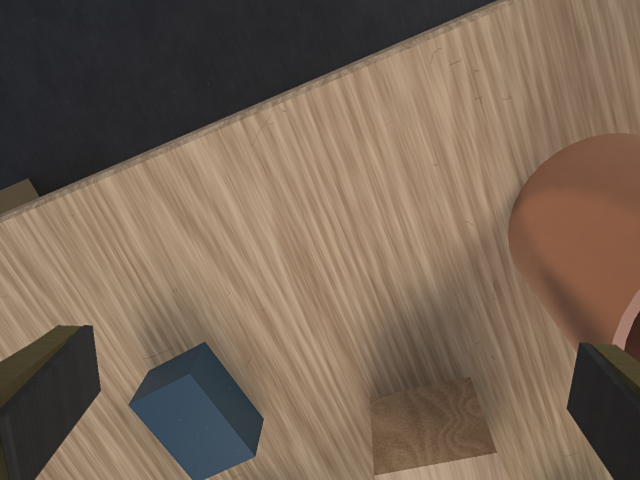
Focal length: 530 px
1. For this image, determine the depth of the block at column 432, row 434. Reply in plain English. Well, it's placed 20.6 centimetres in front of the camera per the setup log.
20.6 centimetres, going by the figure you gave.
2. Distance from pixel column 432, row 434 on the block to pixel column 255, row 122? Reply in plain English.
Straight line: 13.8 centimetres.
